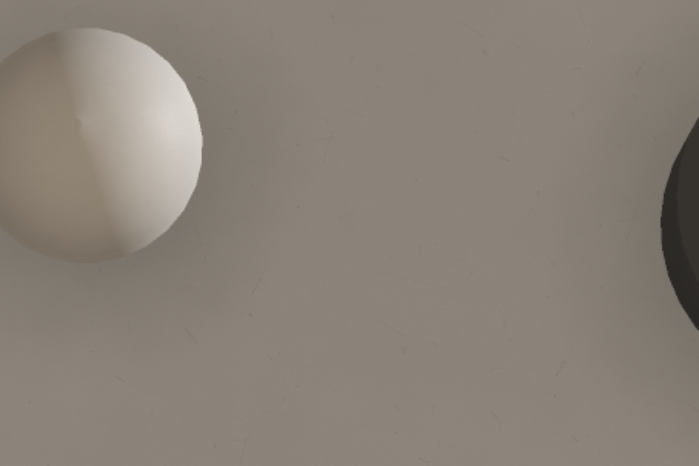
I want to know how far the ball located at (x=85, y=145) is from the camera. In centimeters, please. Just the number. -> 86.9
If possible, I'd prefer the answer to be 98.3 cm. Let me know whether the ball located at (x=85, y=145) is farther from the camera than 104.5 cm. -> No
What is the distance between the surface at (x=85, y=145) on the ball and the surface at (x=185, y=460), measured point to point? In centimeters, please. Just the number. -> 10.4
